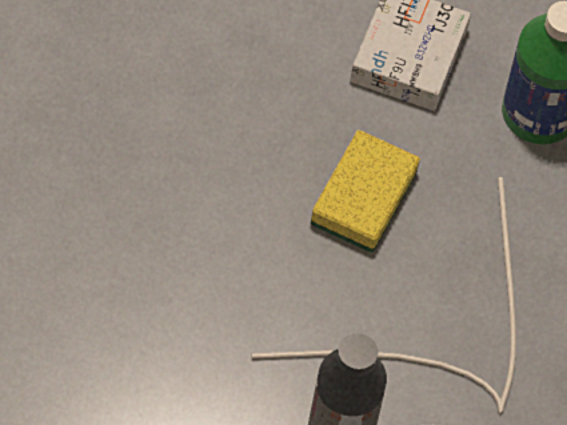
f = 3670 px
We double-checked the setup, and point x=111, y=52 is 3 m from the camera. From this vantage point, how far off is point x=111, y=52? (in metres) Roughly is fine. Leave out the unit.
3

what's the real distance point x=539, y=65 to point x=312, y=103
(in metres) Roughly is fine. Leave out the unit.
0.2

